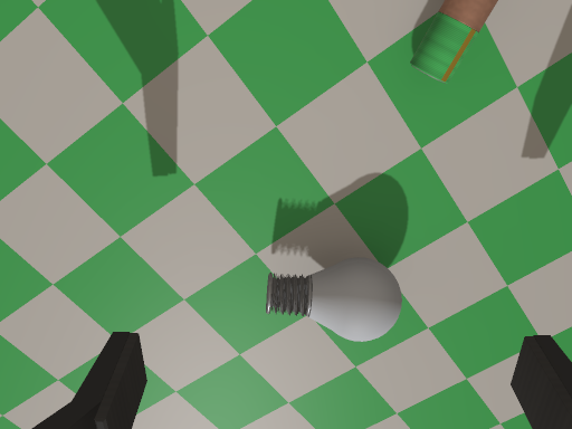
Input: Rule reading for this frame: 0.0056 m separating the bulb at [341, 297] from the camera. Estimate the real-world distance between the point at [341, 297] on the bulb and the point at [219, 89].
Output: 0.063 m
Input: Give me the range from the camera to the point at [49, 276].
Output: 0.152 m
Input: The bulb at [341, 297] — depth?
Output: 0.0056 m can't be right. It looks like about 0.134 m.
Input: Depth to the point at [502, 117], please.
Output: 0.133 m
